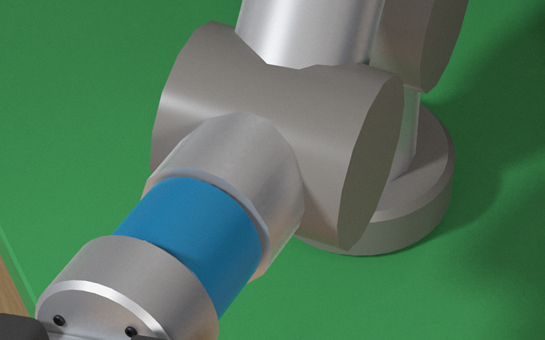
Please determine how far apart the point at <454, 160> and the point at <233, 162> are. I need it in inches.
Around 11.5 inches.
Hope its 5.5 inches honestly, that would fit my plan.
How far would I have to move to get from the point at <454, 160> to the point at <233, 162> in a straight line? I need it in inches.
Around 11.5 inches.
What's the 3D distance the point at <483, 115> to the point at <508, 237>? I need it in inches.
Around 3.8 inches.
